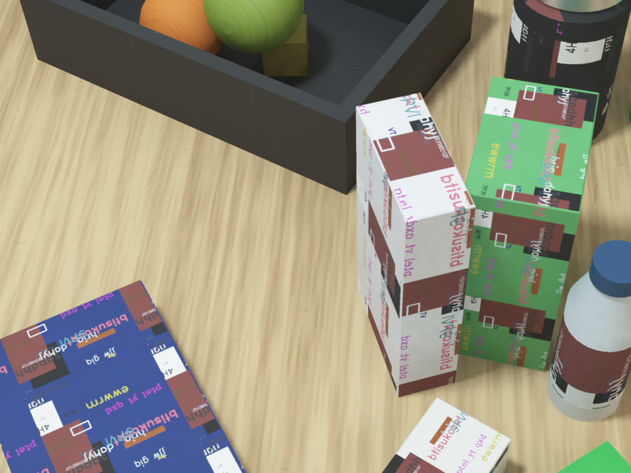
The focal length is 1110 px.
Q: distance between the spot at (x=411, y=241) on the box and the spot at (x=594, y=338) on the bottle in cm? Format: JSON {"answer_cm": 12.6}
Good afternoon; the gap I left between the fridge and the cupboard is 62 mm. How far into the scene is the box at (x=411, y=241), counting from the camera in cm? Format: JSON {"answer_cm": 58.6}
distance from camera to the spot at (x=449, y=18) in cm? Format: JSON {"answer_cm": 85.8}
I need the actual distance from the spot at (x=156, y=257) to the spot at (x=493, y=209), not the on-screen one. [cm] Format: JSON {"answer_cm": 27.6}
